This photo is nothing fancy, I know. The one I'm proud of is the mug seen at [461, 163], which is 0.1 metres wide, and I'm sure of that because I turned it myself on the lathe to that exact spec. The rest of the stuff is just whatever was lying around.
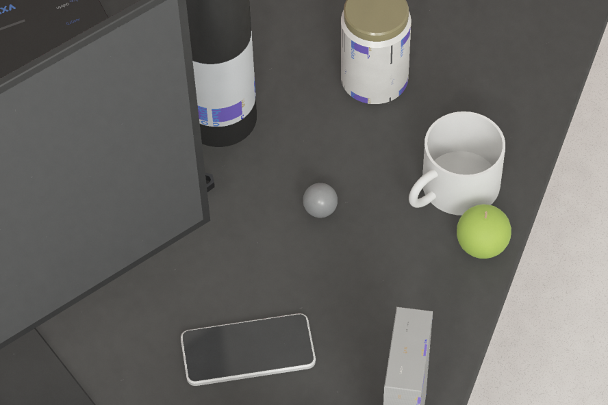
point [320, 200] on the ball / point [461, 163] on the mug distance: 0.2 metres.
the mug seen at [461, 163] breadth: 0.1 metres.
